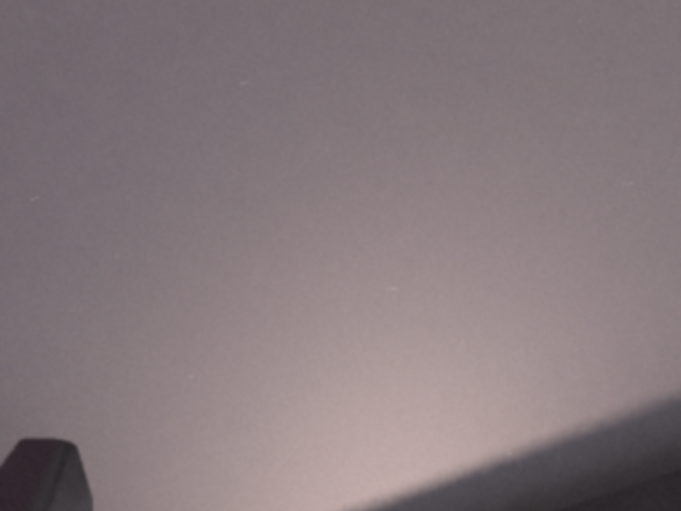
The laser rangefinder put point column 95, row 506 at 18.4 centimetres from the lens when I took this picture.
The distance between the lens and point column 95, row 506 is 18.4 centimetres.
